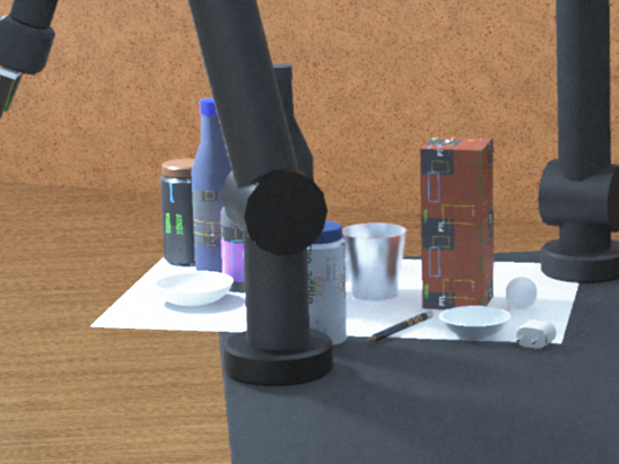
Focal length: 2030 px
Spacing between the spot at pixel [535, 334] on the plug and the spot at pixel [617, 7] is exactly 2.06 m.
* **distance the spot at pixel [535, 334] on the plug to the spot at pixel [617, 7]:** 2.06 m
